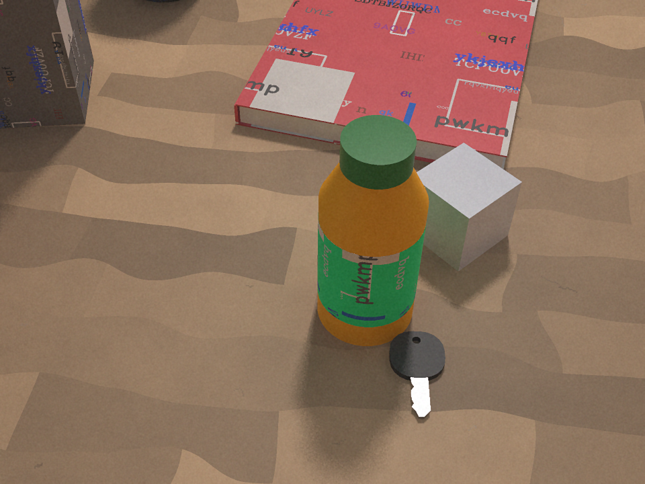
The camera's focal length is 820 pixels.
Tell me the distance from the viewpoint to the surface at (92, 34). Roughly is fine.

22 inches

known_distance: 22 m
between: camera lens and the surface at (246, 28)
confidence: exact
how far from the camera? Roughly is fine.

I think there's been a mix-up: it looks like 22 inches, not 22 m.

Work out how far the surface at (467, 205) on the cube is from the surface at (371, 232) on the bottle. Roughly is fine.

3 inches

